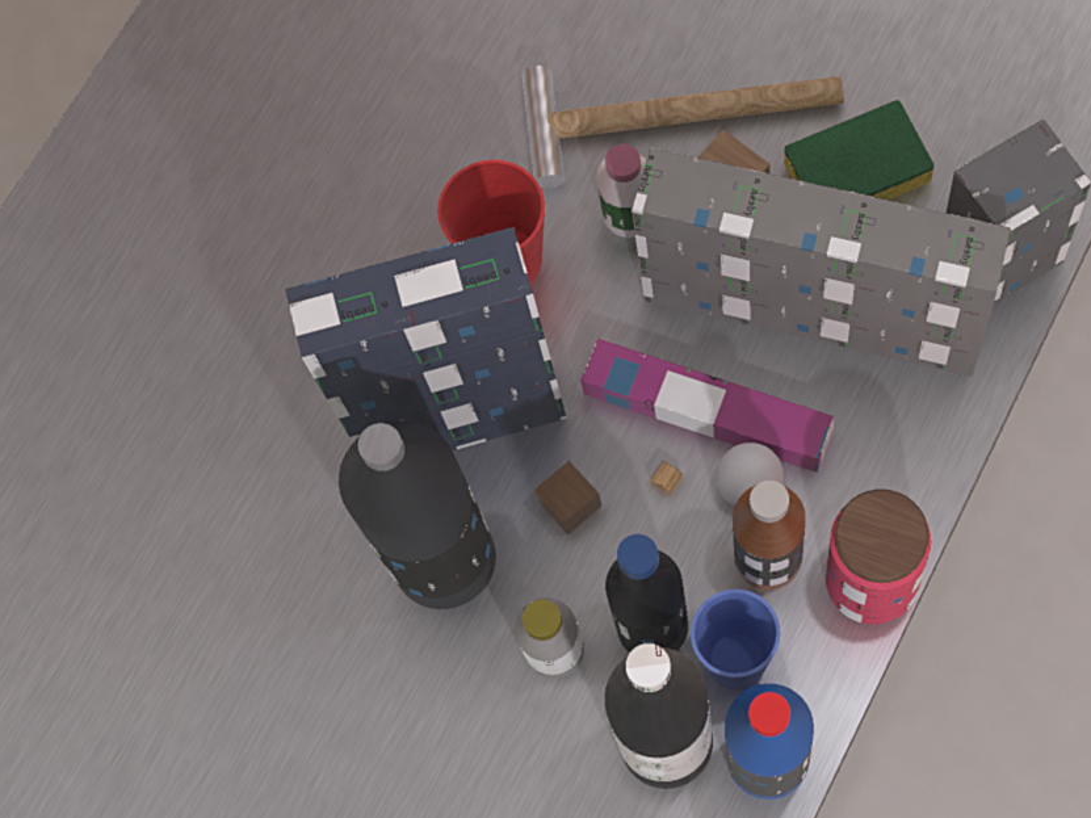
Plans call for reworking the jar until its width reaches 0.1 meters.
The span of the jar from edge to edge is 0.08 meters.
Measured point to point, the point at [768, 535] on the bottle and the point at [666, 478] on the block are 0.17 meters apart.
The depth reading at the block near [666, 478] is 1.73 meters.
